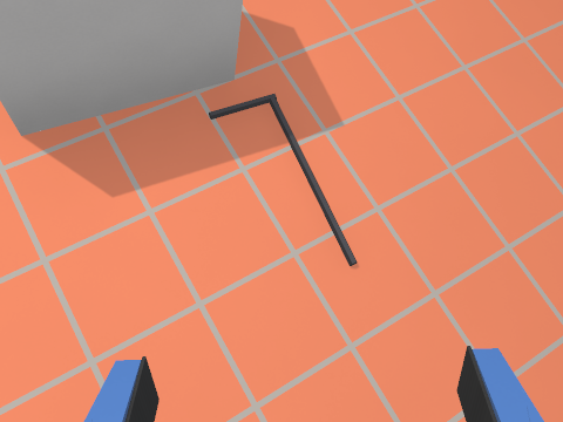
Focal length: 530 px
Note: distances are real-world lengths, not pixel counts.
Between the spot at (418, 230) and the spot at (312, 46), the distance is 0.088 metres.
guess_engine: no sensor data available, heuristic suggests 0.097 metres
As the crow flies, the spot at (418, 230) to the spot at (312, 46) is 0.088 metres.
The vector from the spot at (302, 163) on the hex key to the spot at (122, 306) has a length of 0.08 metres.
